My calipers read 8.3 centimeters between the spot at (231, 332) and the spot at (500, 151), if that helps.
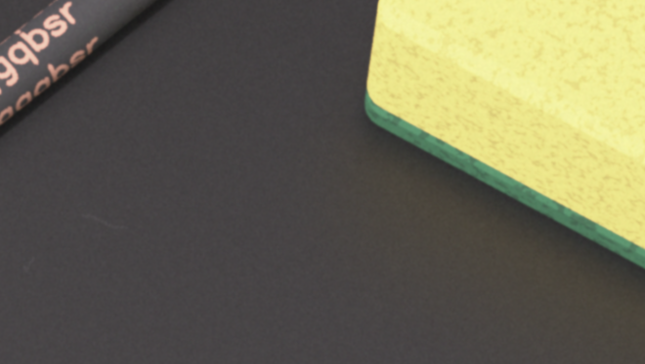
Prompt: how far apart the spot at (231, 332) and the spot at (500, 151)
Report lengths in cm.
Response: 8.3

